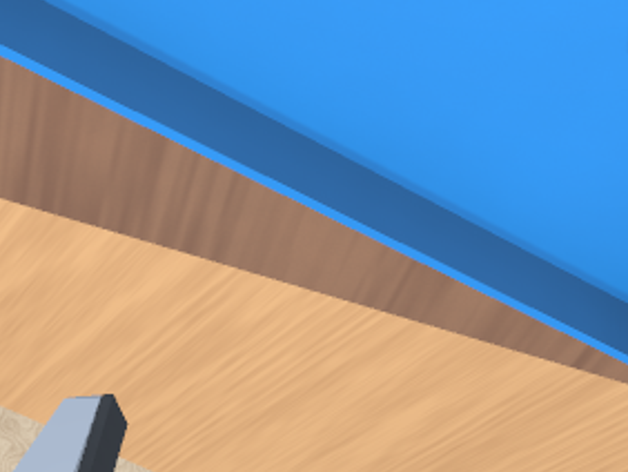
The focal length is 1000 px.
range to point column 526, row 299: 25.6 centimetres
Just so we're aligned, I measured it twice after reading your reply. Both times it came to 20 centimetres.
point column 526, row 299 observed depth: 20 centimetres
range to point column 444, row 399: 25.9 centimetres
